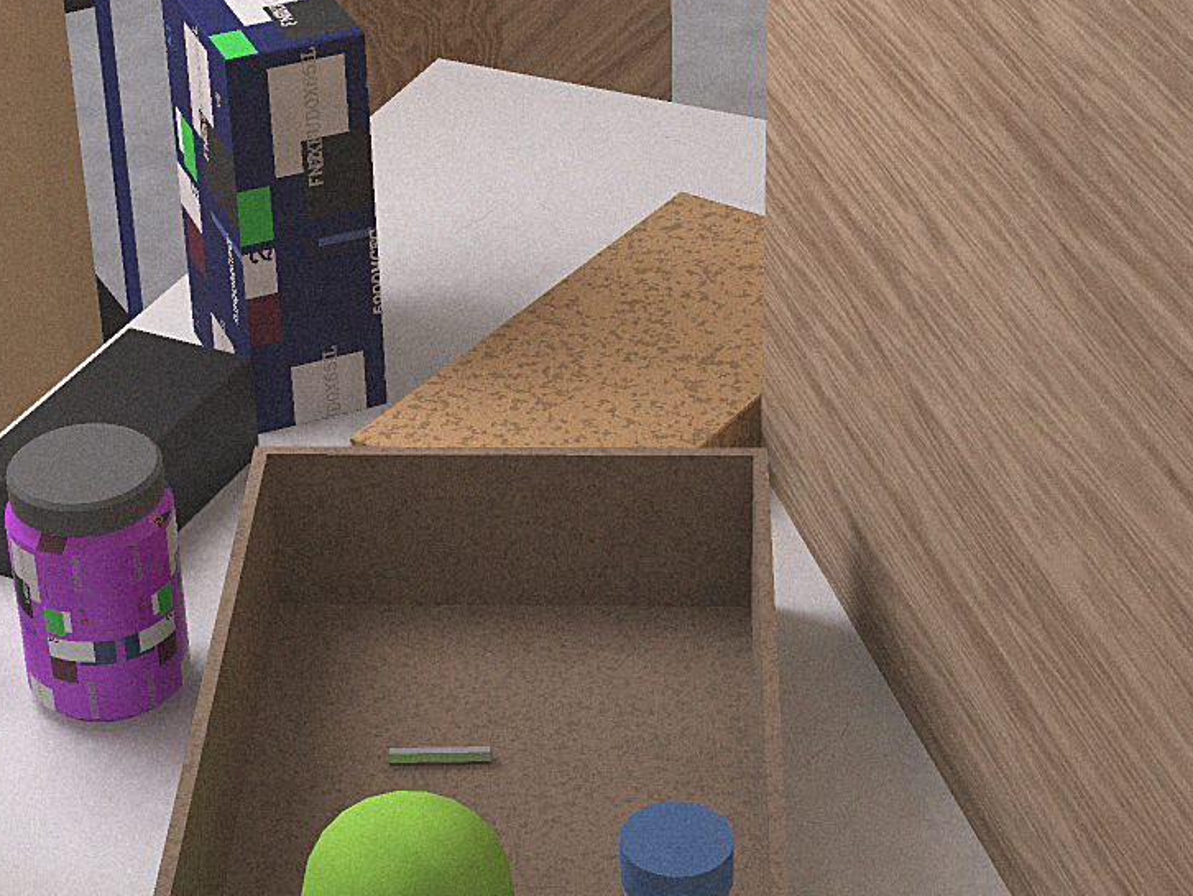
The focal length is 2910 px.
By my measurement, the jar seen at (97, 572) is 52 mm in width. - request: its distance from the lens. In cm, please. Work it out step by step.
Real size = 5.2 cm (your figure)
Edge pixels: (13, 582), (180, 563)
Size in the image = sqrt((180 - 13)**2 + (582 - 563)**2) = 168 px
Distance = focal length * real size / size in the image = 2910 * 5.2 / 168 = 90.1 cm
